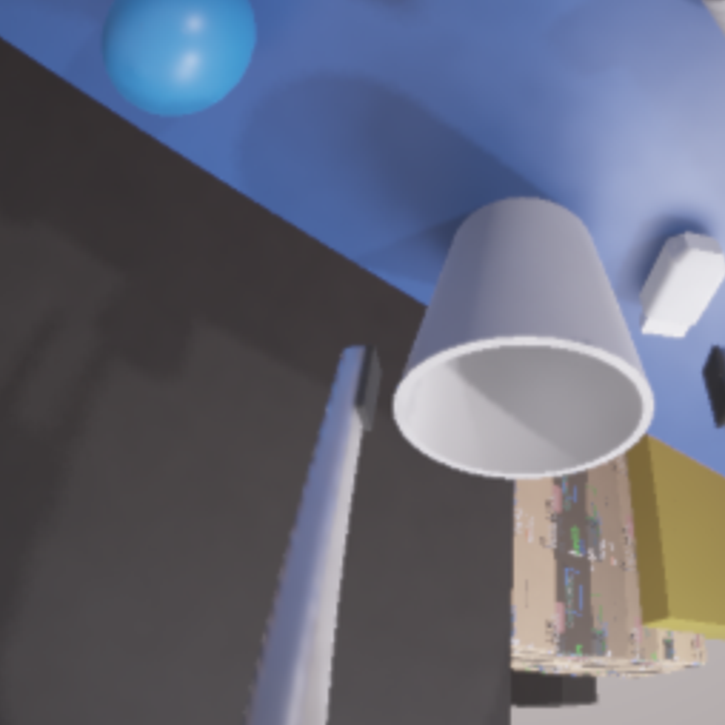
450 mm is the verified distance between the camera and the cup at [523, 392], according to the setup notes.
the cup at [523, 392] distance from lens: 450 mm
